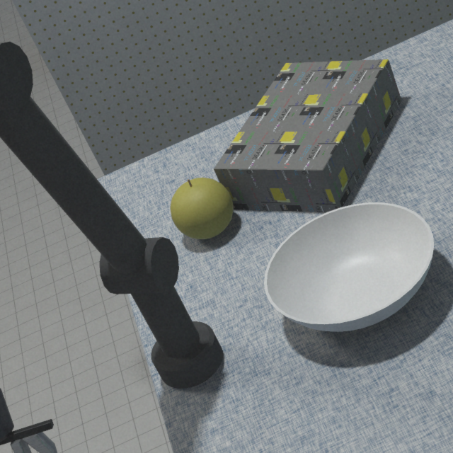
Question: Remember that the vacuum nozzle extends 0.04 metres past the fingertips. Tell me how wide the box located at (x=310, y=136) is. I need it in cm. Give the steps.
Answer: Distance ~ 147.8 cm
Endpoints: (262, 210), (365, 60)
Span in pixels = sqrt((365 - 262)**2 + (210 - 60)**2) = 182 px
Focal length ~ 1190 px
Real span = distance * span in pixels / focal length = 147.8 * 182 / 1190 = 22.6 cm
